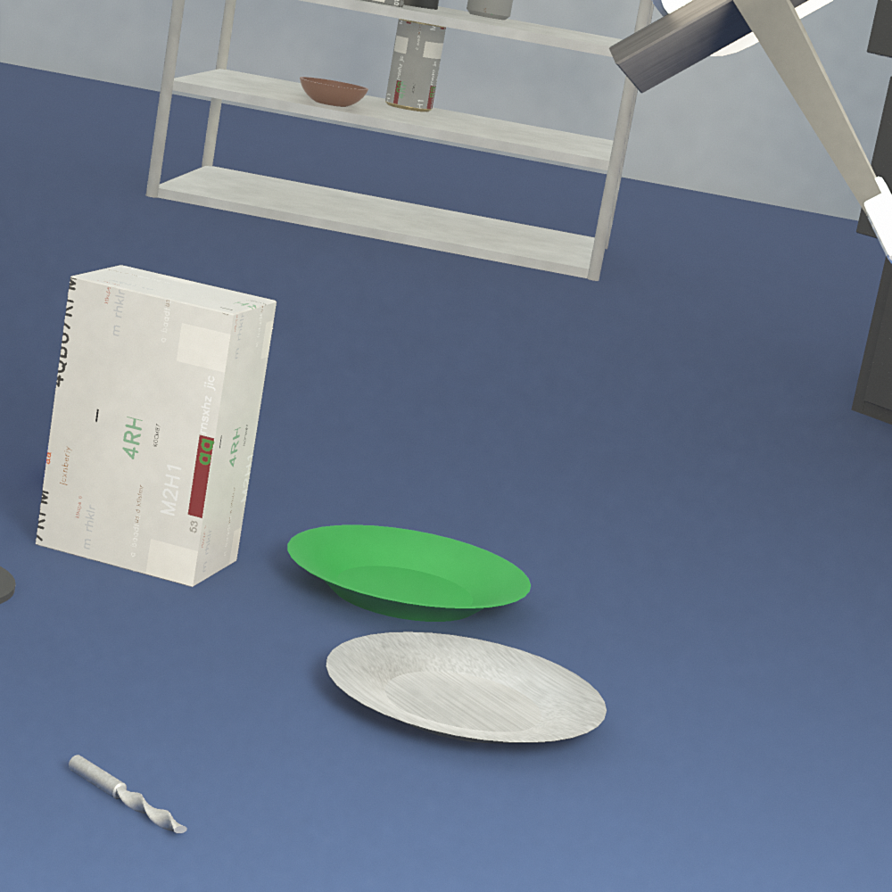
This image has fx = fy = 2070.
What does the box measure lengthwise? roughly 0.176 metres
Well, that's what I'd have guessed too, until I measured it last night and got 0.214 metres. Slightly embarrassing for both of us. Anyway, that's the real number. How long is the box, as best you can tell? 0.214 metres
